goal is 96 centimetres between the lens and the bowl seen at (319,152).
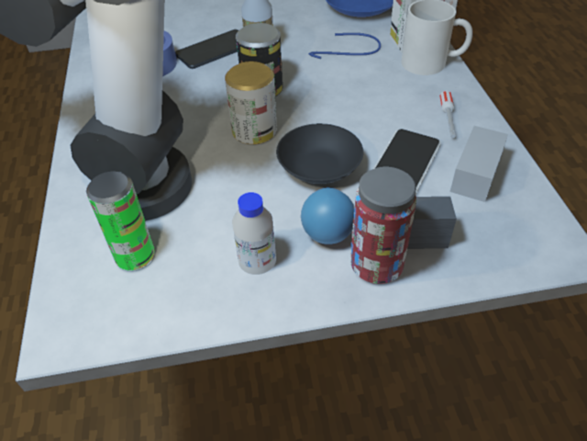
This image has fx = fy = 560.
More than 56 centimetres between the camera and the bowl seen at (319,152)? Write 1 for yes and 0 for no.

1

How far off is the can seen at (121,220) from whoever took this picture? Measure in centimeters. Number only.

65.8

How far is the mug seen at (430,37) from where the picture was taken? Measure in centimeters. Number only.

96.2

